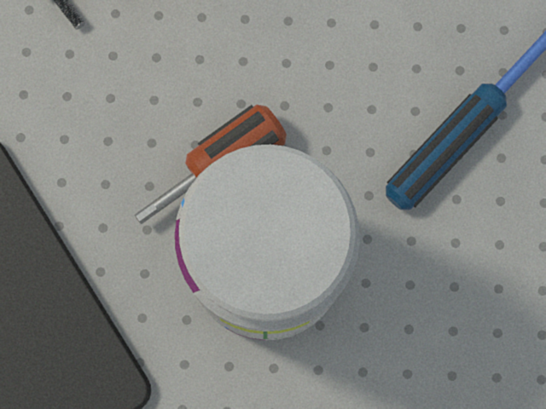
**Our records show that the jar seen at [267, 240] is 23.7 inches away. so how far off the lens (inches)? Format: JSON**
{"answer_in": 23.7}

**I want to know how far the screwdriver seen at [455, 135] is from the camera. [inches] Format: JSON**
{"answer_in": 29.6}

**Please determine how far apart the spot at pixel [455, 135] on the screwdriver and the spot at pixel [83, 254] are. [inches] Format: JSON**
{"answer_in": 8.2}

